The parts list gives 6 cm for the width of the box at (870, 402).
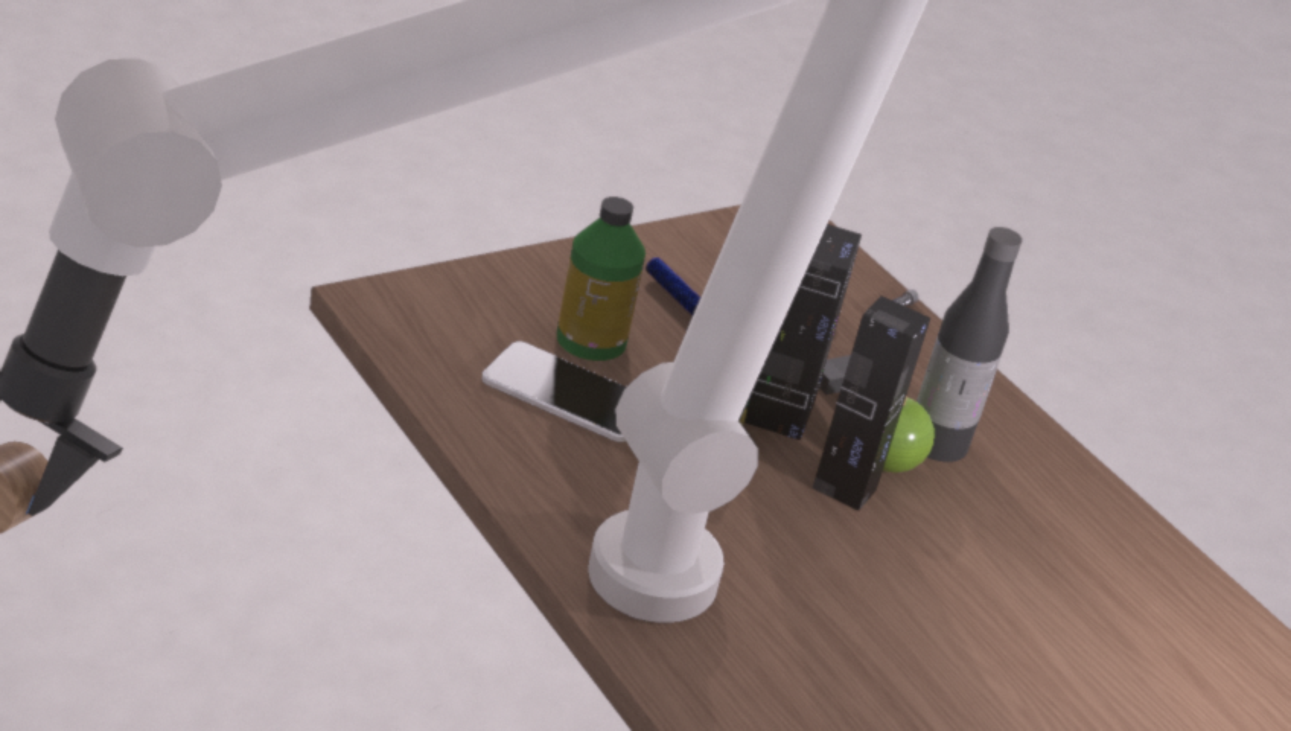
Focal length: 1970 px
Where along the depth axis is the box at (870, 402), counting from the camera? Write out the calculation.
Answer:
Actual span = 6.0 cm (your figure)
Edges: (839, 393), (900, 413)
Apparent span = √((900 − 839)² + (413 − 393)²) = 64 px
Depth = focal length × actual span / apparent span = 1970 × 6.0 / 64 = 184.7 cm
